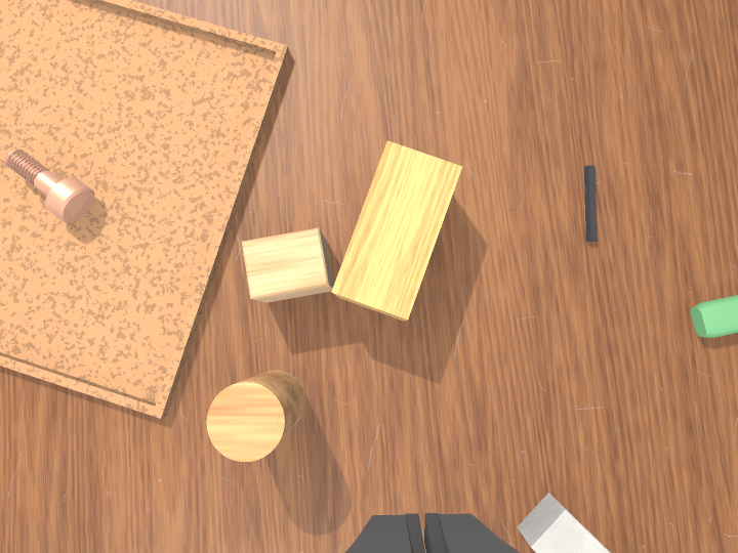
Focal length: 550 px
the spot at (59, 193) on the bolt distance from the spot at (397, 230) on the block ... 236 mm.
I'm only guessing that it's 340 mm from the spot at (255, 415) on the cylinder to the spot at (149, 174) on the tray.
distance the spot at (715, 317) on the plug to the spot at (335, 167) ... 289 mm.
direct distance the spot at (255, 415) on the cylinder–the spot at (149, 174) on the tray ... 211 mm.
